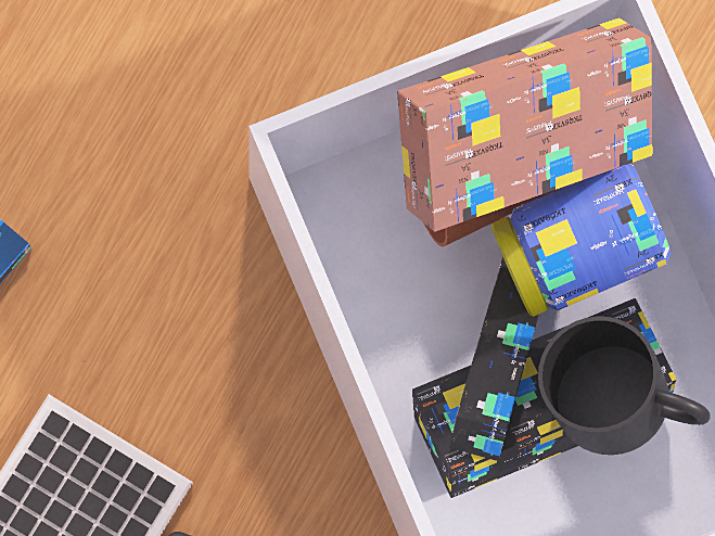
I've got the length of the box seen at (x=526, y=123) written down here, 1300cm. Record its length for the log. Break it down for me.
1300cm can't be right, so I'll go by the picture.
Distance from the camera ≈ 163.3 cm
Endpoints: (404, 164), (651, 83)
Size in the image = √((651 − 404)² + (164 − 83)²) = 260 px
Focal length ≈ 2340 px
True size = distance from the camera × size in the image ÷ focal length = 163.3 × 260 ÷ 2340 = 18.1 cm
